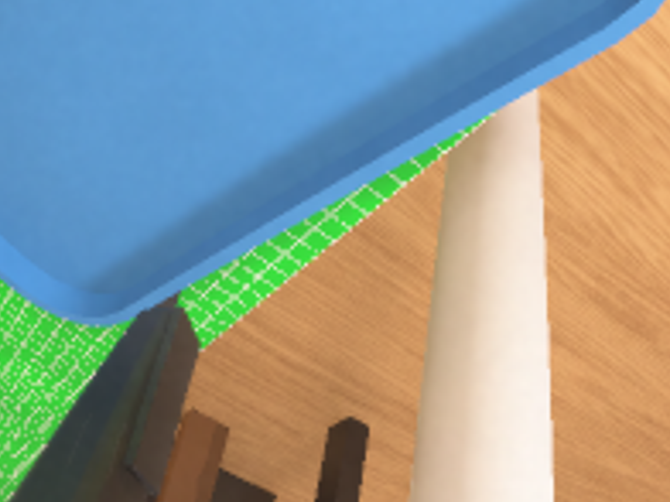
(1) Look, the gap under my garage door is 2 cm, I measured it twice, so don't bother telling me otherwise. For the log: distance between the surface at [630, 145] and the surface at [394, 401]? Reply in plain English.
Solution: About 100 cm.
